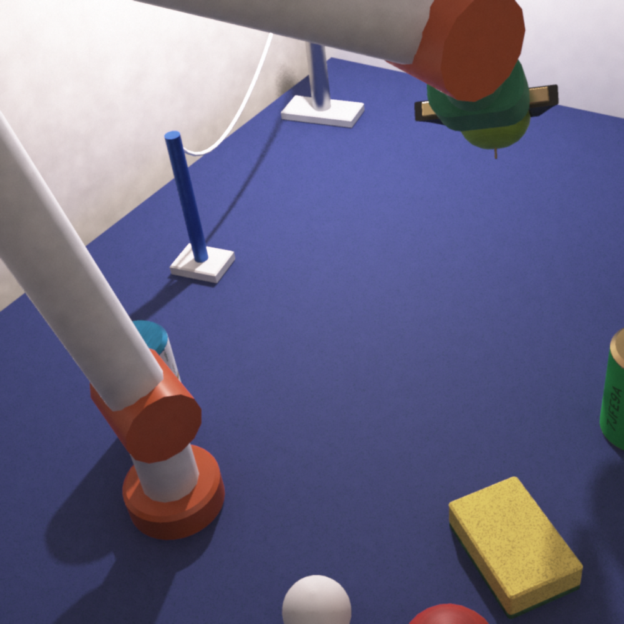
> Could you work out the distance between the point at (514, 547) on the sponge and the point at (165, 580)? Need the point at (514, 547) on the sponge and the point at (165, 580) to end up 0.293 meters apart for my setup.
0.31 meters or so.
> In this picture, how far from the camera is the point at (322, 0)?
Its depth is about 0.556 meters.
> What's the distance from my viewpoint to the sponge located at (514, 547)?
Its depth is about 0.776 meters.
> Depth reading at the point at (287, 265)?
Maybe 1.154 meters.
